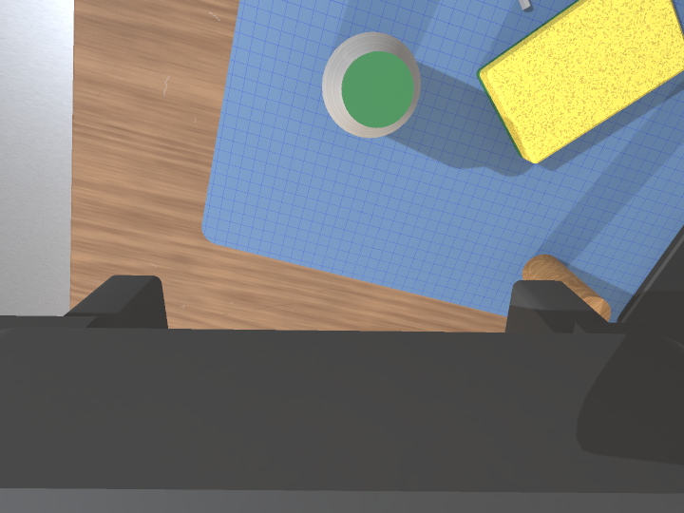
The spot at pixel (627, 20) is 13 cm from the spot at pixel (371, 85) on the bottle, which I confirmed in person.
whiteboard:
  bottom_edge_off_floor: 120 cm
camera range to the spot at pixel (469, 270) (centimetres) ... 25.1
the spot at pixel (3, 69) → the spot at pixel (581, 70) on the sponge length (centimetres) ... 90.8
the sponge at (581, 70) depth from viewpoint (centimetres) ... 19.3
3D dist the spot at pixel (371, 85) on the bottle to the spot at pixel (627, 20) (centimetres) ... 13
